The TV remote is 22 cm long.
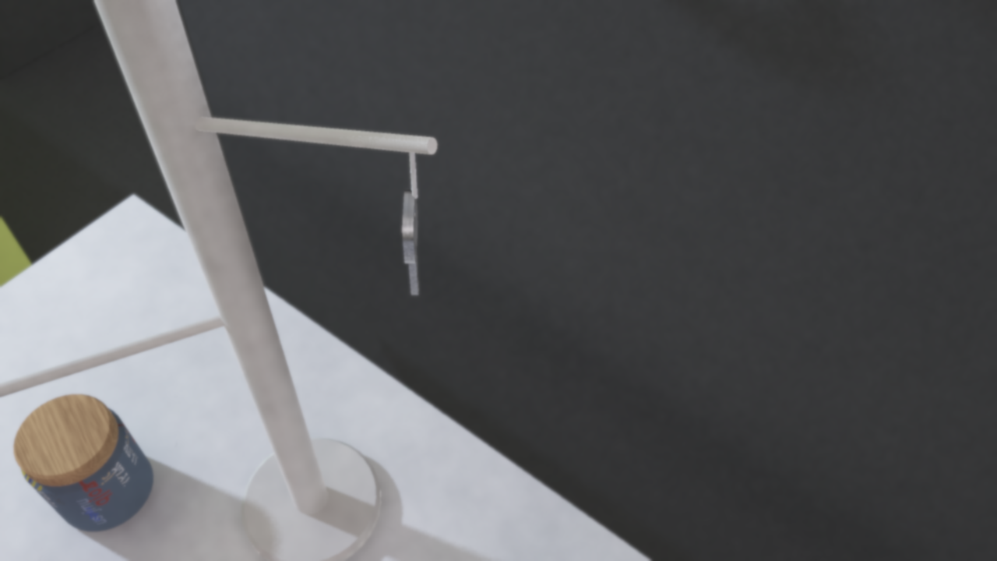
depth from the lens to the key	29 cm
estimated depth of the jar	57 cm
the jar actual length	11 cm
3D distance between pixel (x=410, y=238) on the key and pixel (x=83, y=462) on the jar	40 cm
